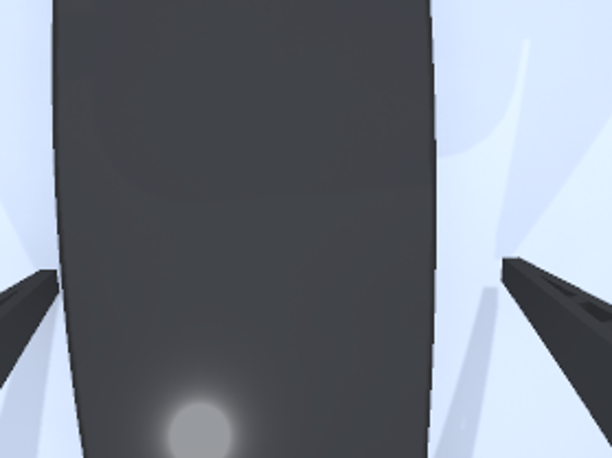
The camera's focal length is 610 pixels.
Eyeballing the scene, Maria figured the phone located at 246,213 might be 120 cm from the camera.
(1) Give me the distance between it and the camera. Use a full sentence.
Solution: The phone located at 246,213 sits 11.5 cm from the camera.
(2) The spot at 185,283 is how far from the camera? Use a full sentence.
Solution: Along the camera's viewing axis, the spot at 185,283 is 11.6 cm out.
